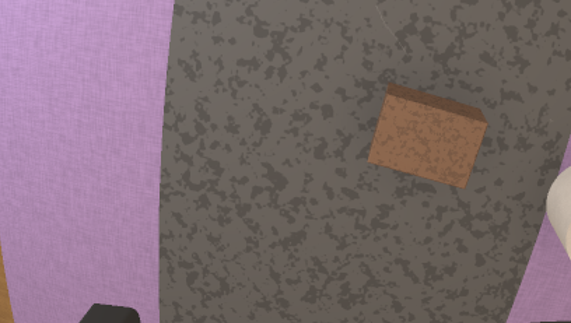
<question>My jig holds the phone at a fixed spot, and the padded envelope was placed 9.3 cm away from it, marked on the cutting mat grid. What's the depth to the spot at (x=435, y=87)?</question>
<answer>about 32.9 cm</answer>
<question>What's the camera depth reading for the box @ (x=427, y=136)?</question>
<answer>about 30.3 cm</answer>
